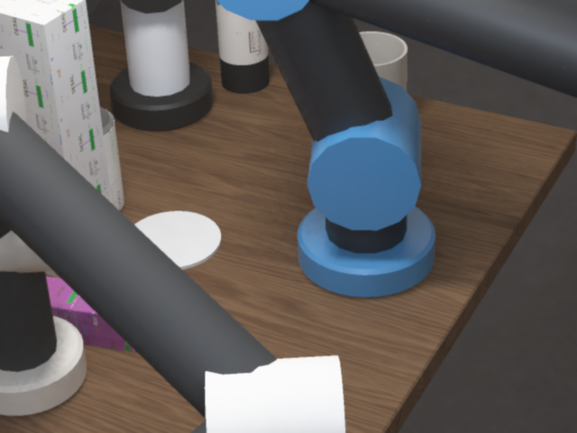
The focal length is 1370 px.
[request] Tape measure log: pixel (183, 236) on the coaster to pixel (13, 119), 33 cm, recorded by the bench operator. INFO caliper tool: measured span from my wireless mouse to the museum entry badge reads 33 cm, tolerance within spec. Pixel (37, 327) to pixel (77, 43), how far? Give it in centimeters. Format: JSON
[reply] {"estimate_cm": 19.2}
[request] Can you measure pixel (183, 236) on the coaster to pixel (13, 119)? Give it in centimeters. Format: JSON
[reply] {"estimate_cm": 33}
